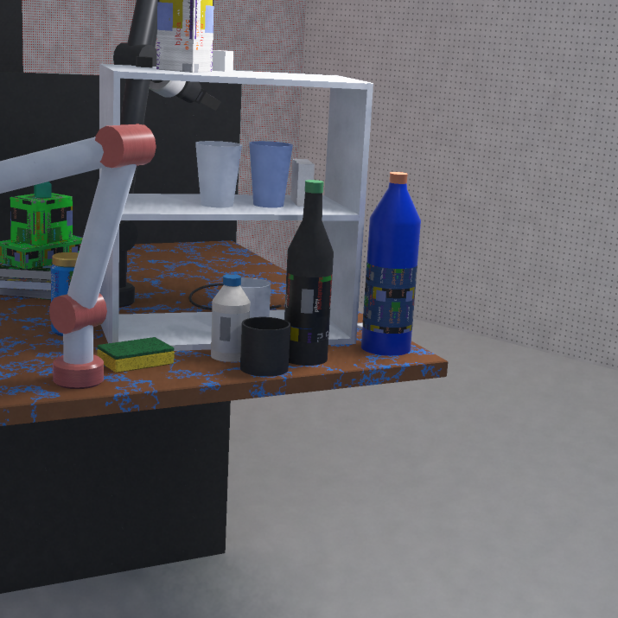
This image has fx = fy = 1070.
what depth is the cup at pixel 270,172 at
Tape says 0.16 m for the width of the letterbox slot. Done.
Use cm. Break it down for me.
Actual size ~ 6.2 cm
Endpoints: (251, 174), (288, 174)
Size in pixels = 288 - 251 = 37 px
Depth = focal length * actual size / size in pixels = 1070 * 6.2 / 37 = 179.3 cm
